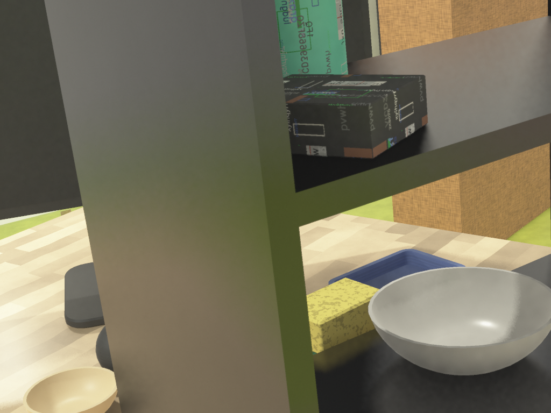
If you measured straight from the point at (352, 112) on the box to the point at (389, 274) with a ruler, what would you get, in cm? They're about 53.4 centimeters apart.
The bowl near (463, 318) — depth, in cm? About 81.7 centimeters.
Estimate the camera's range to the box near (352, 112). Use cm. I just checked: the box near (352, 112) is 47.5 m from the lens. It looks closer to 47.5 centimeters, so I'd double-check that 47.5 m.
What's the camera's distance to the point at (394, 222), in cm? Looks like 114.6 centimeters.
